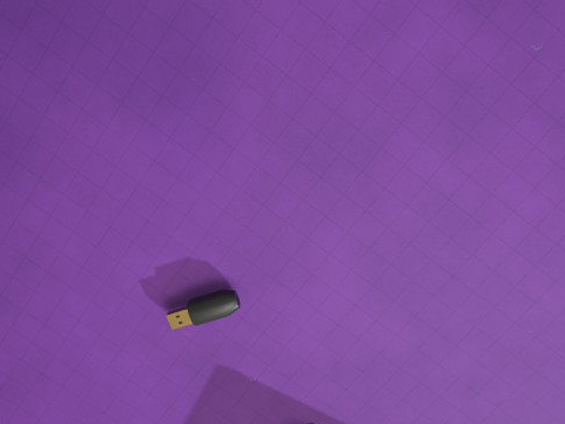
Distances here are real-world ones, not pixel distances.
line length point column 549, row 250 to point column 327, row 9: 15.1 cm
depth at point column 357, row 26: 21.9 cm
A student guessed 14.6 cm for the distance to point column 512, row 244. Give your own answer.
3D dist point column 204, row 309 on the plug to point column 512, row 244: 14.8 cm
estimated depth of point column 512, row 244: 24.3 cm
